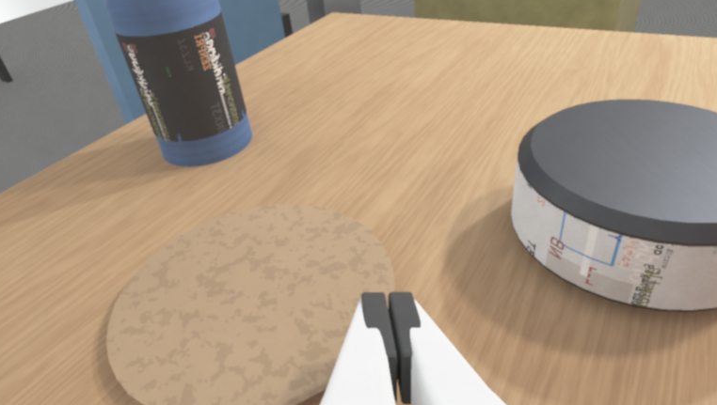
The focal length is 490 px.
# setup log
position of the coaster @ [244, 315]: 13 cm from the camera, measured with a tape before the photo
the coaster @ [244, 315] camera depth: 13 cm
